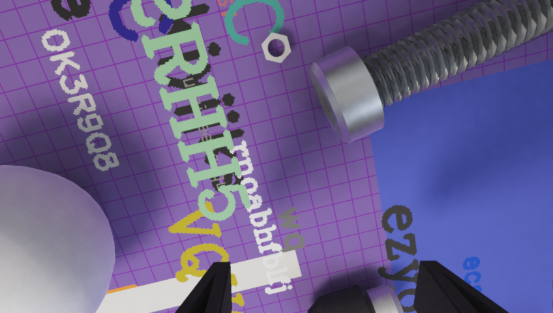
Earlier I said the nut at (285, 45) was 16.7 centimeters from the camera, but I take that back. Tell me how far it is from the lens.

~12.2 centimeters

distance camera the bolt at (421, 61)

~10.8 centimeters

